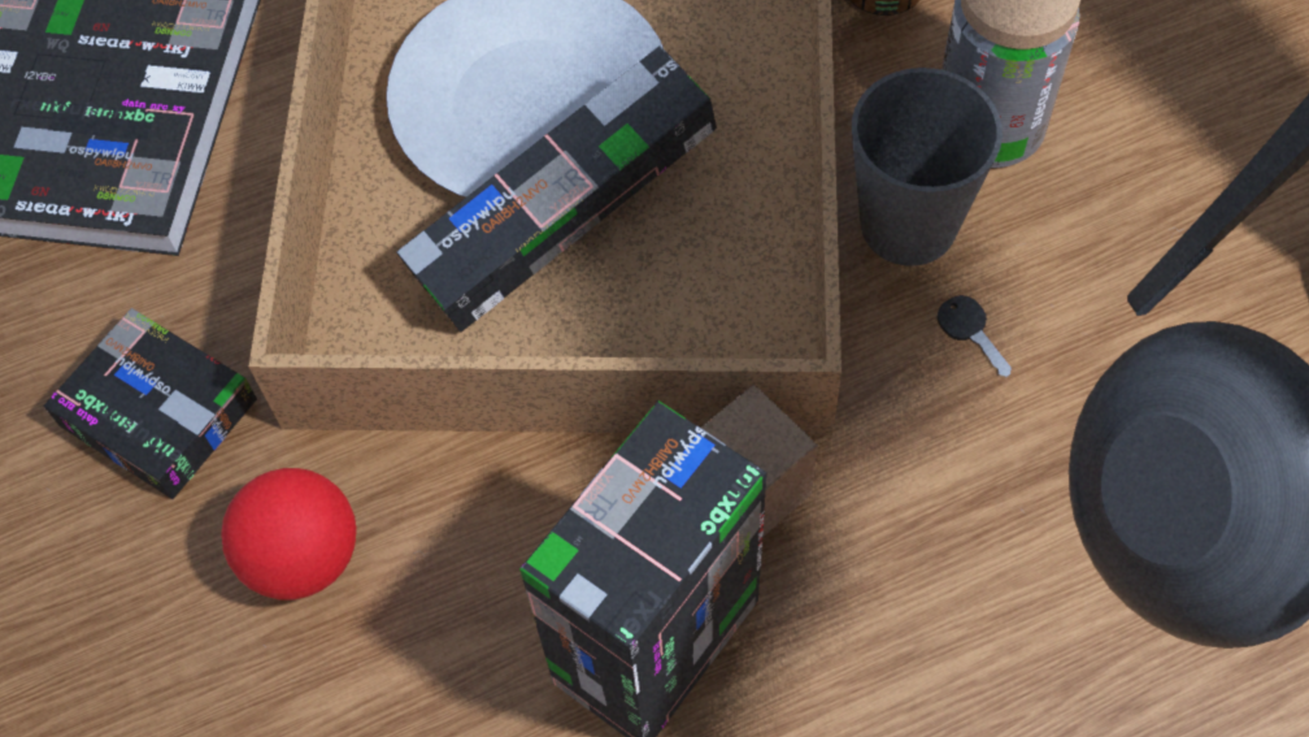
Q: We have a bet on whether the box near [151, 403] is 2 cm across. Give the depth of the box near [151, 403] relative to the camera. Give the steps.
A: True size ≈ 8.6 cm
Opposite edges: (86, 359), (219, 445)
Size in pixels = √((219 − 86)² + (445 − 359)²) = 158 px
Focal length ≈ 1690 px
Distance = focal length × true size ÷ size in pixels = 1690 × 8.6 ÷ 158 = 92.0 cm
